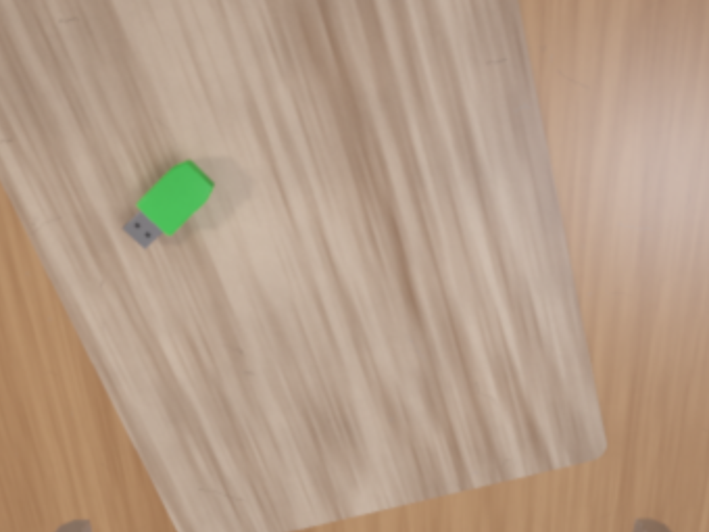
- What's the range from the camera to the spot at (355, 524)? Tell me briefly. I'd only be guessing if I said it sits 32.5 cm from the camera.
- Roughly 32.2 cm.
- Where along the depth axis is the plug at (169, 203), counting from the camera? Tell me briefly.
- 25.6 cm or so.
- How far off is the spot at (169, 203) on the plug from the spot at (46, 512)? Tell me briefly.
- Estimated: 17.4 cm.
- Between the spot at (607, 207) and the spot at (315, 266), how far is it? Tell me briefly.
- Straight line: 11.8 cm.
